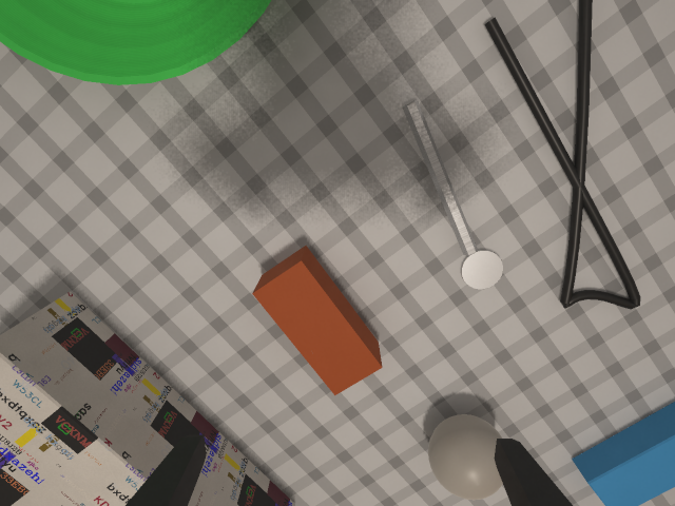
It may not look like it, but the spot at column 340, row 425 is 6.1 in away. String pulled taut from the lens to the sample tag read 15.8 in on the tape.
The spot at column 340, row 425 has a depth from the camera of 6.1 in.
